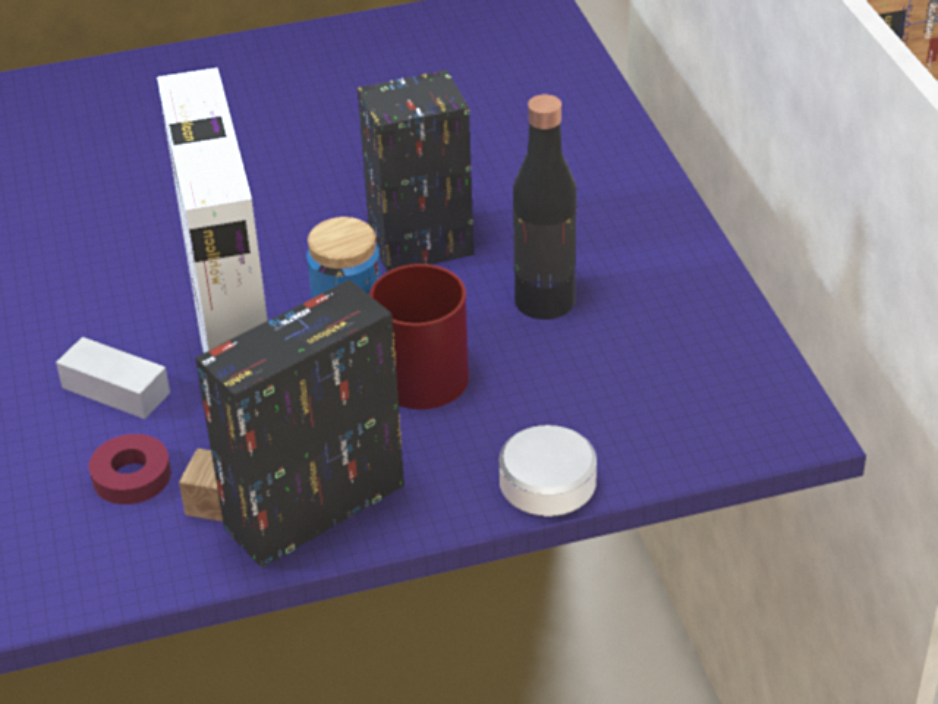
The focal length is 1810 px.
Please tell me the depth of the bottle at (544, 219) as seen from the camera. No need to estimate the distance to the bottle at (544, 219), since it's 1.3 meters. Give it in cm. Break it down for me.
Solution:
Depth: about 130.0 cm (your figure)
So the depth is 130.0 cm.
